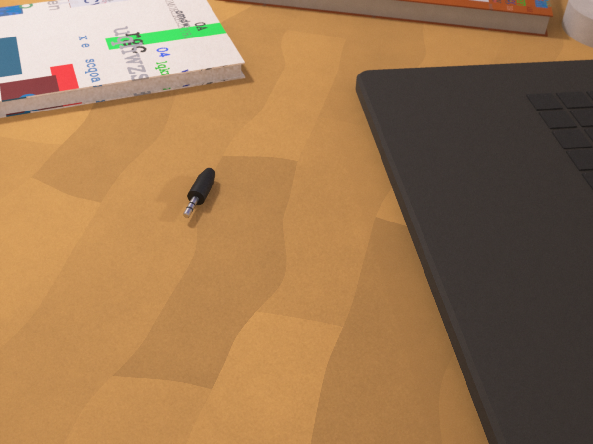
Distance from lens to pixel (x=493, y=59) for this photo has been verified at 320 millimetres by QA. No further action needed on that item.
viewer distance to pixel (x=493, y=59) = 320 millimetres
